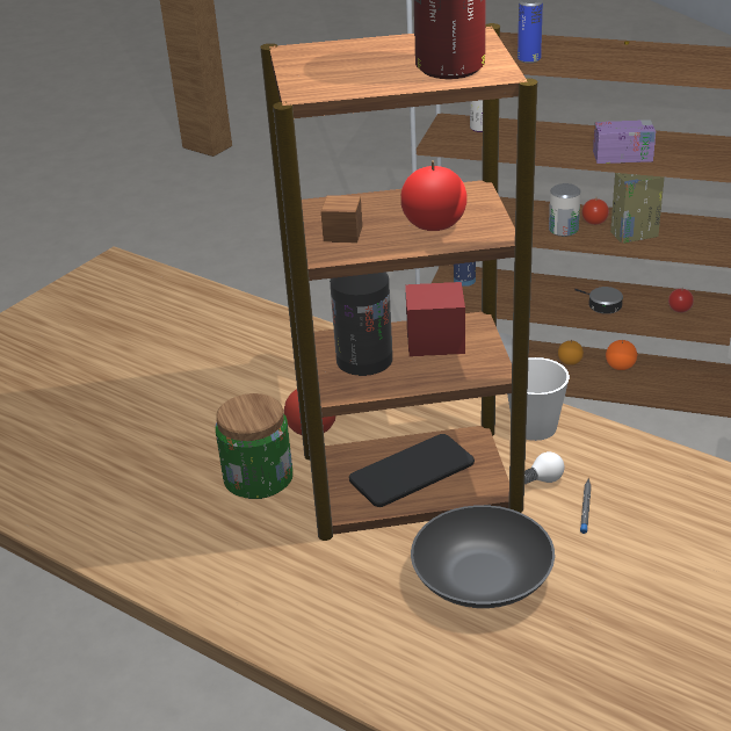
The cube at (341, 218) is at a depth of 51 in.
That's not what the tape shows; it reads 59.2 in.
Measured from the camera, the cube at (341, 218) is 59.2 in away.
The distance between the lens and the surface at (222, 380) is 80.2 in.
